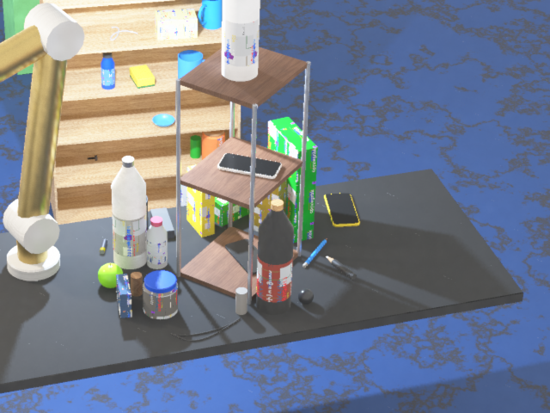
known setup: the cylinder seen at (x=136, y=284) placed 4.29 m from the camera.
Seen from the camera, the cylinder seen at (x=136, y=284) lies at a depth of 4.29 m.
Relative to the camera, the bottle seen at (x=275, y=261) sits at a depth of 4.17 m.
